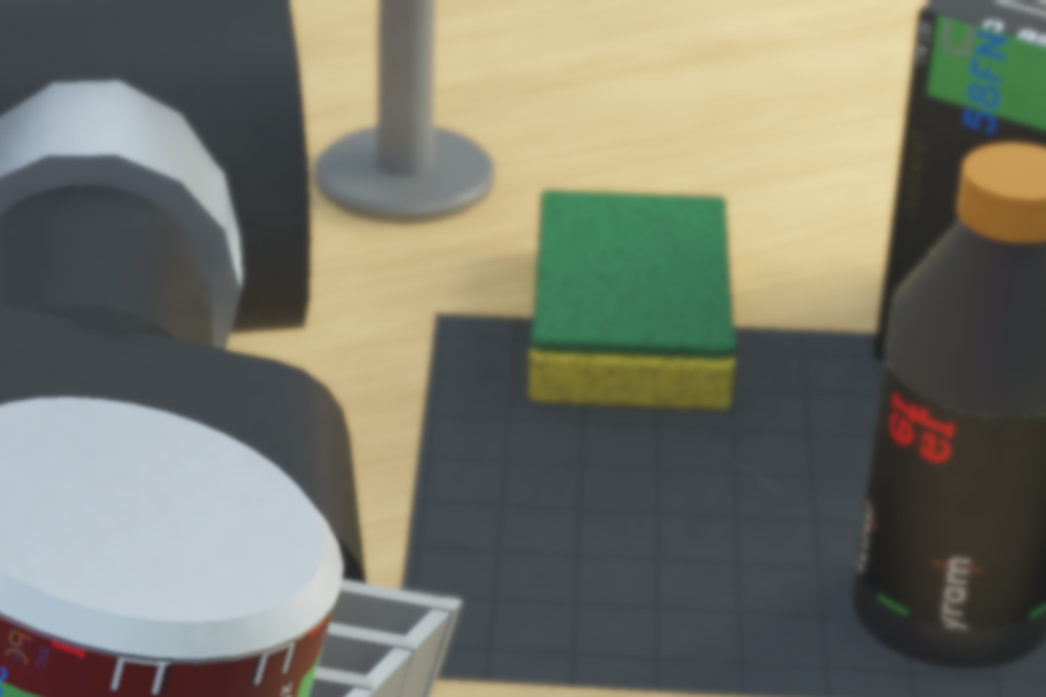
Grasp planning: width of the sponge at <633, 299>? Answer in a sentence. I'd estimate 0.066 m.
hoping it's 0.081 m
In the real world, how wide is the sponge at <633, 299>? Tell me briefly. Close to 0.066 m.
